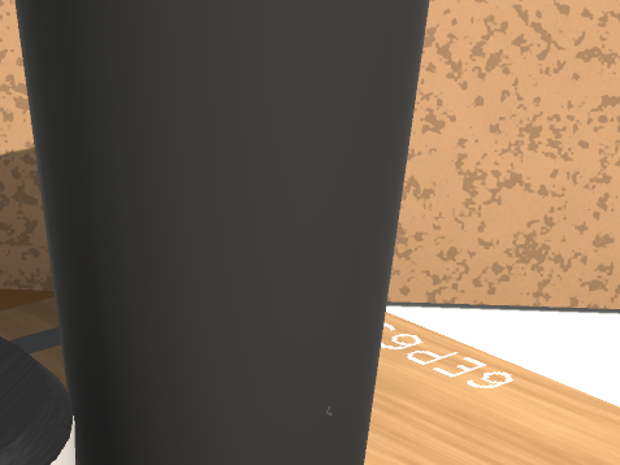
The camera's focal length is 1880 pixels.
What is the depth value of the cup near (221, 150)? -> 301 mm
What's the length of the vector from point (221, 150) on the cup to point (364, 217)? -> 31 mm
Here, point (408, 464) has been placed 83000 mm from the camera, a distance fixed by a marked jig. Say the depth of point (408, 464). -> About 360 mm, going by the photo. Is 83000 mm a typo?
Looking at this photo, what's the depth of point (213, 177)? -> 303 mm
